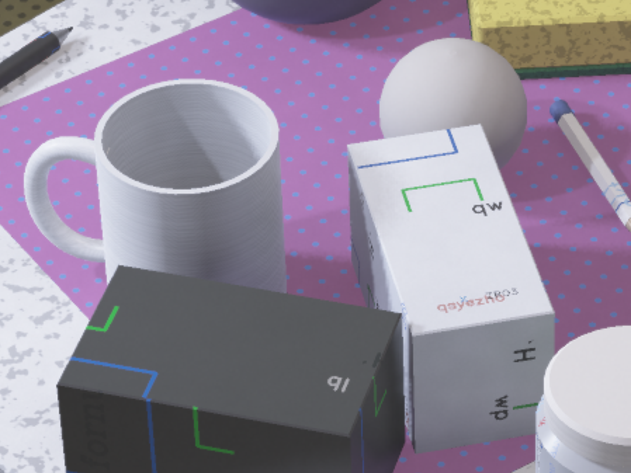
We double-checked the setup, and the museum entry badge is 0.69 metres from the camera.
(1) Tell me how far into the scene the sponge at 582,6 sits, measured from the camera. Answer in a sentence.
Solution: The depth is 1.71 metres.
